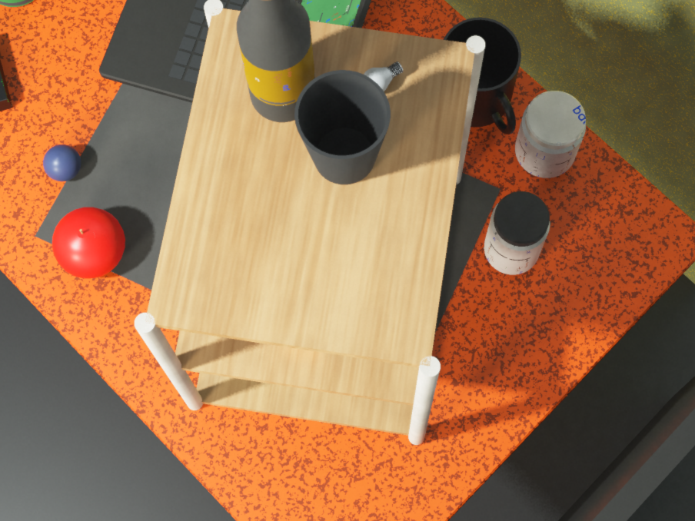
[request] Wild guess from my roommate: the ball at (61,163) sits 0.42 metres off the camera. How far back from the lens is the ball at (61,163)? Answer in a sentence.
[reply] The depth is 1.6 metres.
